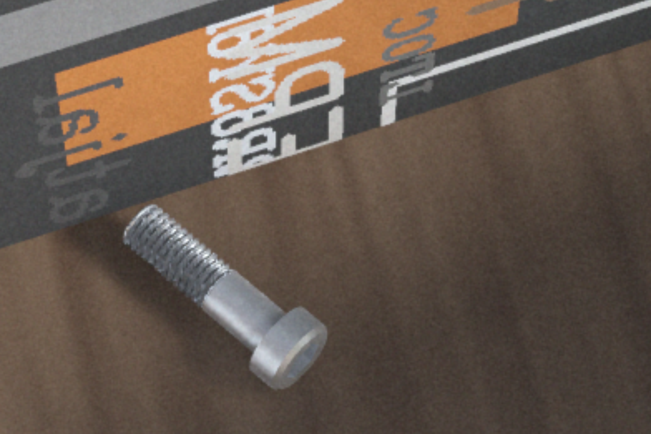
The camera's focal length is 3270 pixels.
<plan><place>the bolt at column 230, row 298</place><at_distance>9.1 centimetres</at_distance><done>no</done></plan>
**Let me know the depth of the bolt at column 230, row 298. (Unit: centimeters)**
37.2 centimetres.

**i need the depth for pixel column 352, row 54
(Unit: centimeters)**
37.1 centimetres.

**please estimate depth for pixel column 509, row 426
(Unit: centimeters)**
37.4 centimetres.

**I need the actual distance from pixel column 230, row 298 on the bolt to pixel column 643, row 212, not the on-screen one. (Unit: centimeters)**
5.1 centimetres.

